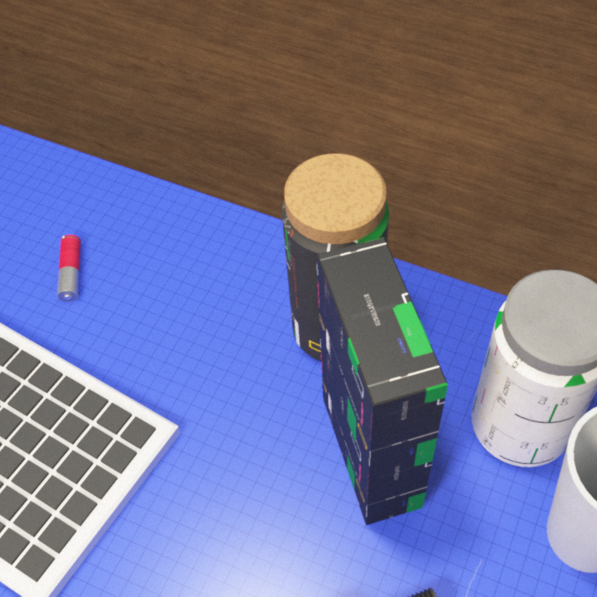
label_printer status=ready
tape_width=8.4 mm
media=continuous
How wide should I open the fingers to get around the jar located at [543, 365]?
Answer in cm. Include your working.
Depth ≈ 47.7 cm
Edges: (490, 342), (594, 394)
Size in the image = √((594 - 490)² + (394 - 342)²) = 116 px
Focal length ≈ 880 px
Actual size = depth · size in the image / focal length = 47.7 · 116 / 880 = 6.3 cm
